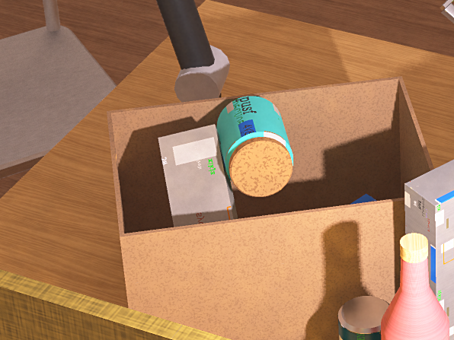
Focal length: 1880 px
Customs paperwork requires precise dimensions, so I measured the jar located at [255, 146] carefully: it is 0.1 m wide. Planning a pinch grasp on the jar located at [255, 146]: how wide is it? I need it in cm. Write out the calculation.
Physical span = 10.0 cm (from the question)
There's nothing to calculate: the width is 10.0 cm.
